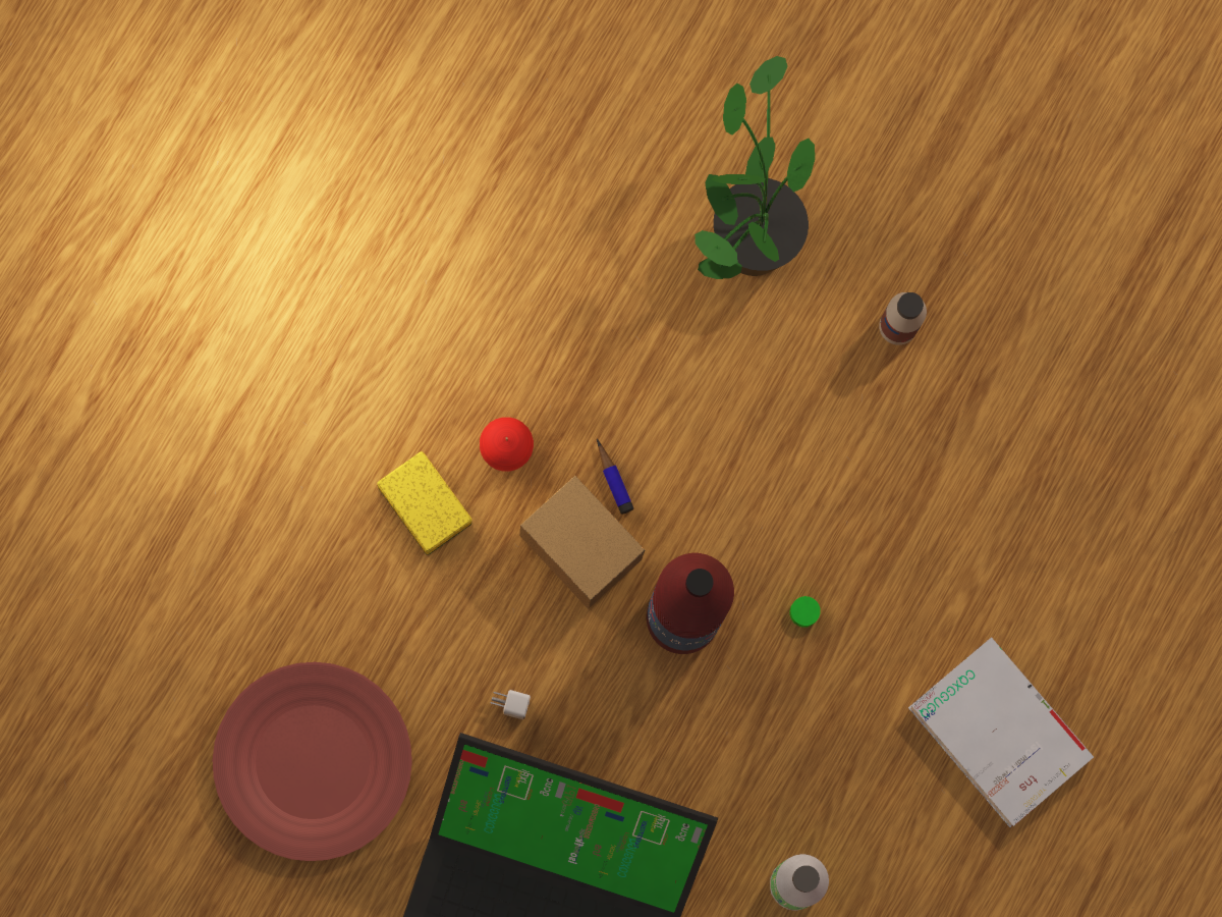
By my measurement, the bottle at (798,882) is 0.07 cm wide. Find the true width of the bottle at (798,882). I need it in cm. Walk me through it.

0.07 cm can't be right, so I'll go by the picture.
Distance from the camera ≈ 391.6 cm
Edges: (774, 897), (824, 867)
Apparent span = sqrt((824 - 774)^2 + (897 - 867)^2) = 58 px
Focal length ≈ 3410 px
Actual span = distance from the camera * apparent span / focal length = 391.6 * 58 / 3410 = 6.7 cm
